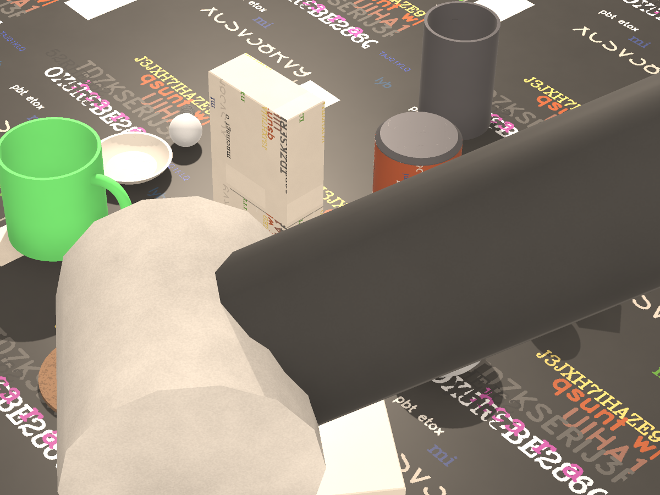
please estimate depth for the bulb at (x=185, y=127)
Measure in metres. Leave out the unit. 1.439
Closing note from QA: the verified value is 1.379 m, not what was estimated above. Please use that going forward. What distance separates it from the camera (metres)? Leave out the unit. 1.379
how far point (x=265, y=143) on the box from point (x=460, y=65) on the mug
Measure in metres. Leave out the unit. 0.26
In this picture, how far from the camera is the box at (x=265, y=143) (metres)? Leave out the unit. 1.175
